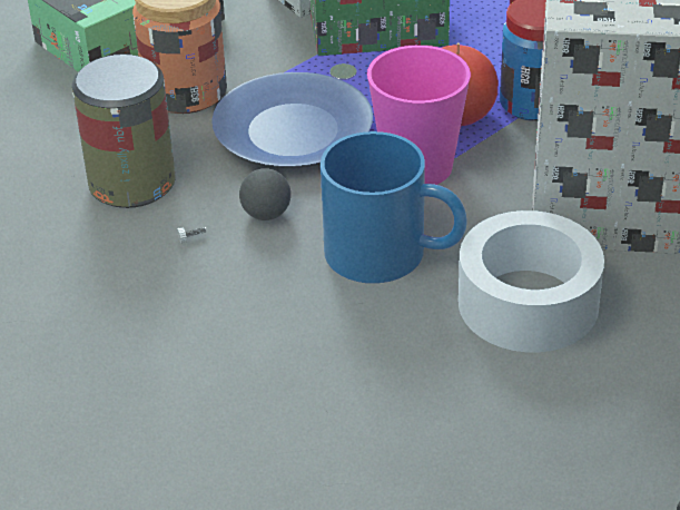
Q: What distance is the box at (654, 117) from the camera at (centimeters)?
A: It's roughly 111.6 cm from the lens.
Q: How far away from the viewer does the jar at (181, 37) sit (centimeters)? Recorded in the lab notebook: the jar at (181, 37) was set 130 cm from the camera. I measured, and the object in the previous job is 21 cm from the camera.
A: That's 130 cm.
